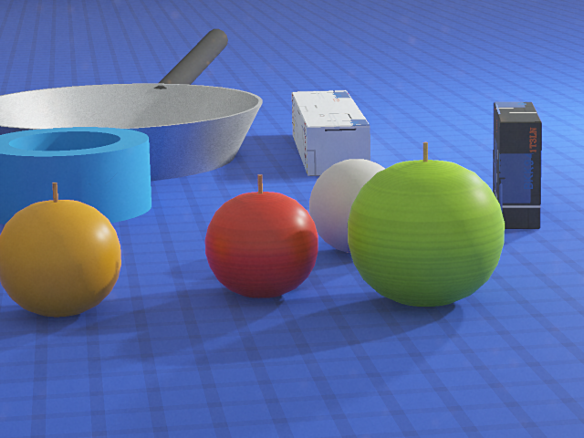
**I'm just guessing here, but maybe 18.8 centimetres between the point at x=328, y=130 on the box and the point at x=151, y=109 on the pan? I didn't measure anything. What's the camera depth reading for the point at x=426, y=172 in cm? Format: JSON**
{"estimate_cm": 78.9}

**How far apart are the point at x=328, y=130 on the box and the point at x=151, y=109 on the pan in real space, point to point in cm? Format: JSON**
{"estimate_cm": 23.9}

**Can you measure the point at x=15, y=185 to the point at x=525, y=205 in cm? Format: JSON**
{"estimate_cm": 33.2}

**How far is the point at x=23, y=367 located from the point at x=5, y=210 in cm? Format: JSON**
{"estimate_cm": 30.7}

